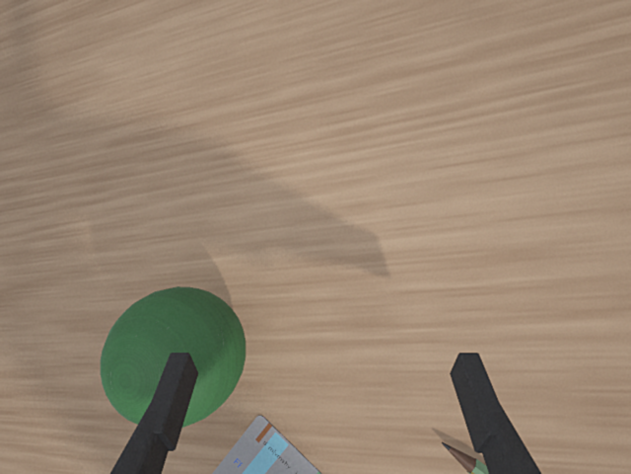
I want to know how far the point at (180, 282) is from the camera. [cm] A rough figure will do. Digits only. 21
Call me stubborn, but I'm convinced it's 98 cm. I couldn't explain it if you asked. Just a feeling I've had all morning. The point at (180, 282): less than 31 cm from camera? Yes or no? yes
